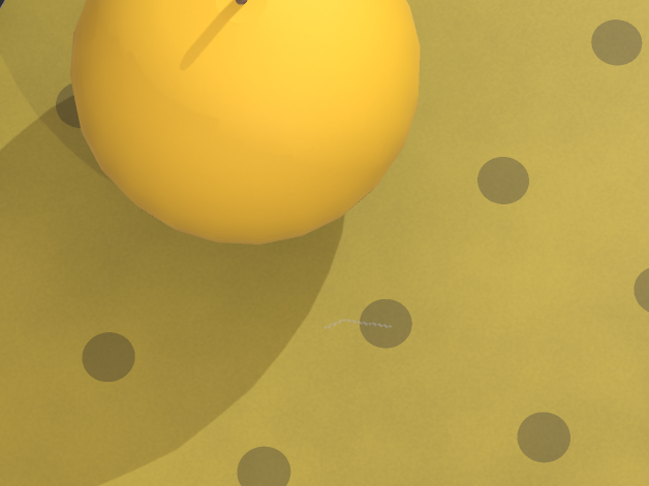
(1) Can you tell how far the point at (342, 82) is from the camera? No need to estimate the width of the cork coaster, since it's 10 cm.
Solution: Approx. 71.1 cm.
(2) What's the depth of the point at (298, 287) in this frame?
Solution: Approx. 75.8 cm.
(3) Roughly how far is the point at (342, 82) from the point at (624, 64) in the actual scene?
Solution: Approx. 9.2 cm.
